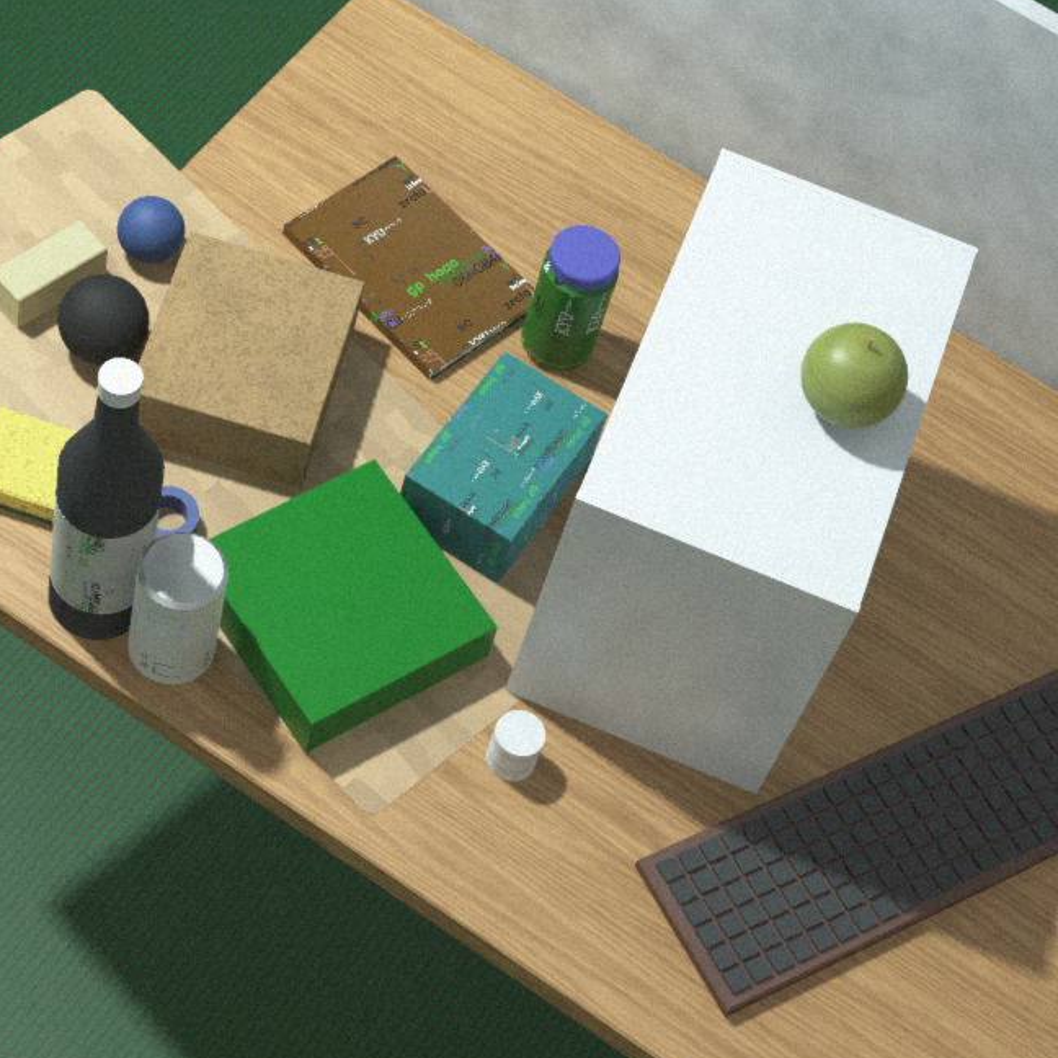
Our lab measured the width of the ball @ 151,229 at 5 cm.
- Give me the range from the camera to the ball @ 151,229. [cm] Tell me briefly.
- The ball @ 151,229 is at a depth of 209 centimeters.
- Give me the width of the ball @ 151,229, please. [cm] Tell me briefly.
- The width across the ball @ 151,229 works out to 5 centimeters.
